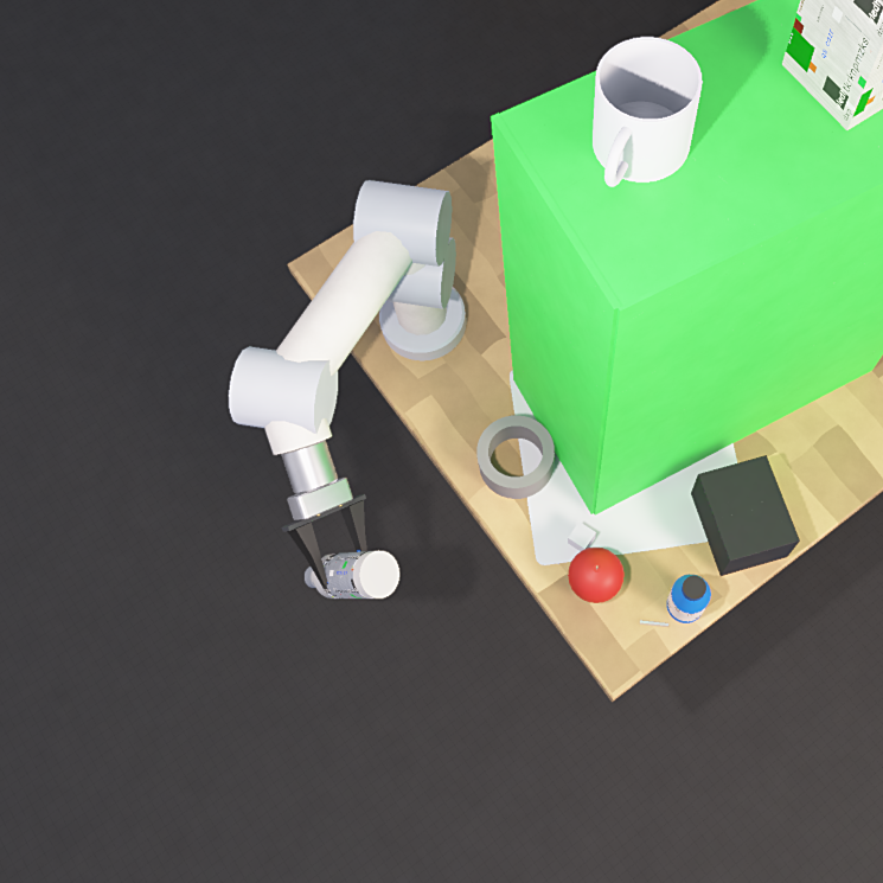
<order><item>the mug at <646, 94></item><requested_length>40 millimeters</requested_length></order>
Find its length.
The overall length of the mug at <646, 94> works out to 124 millimeters.
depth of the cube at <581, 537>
In camera coordinates, the cube at <581, 537> has a depth of 1444 millimeters.
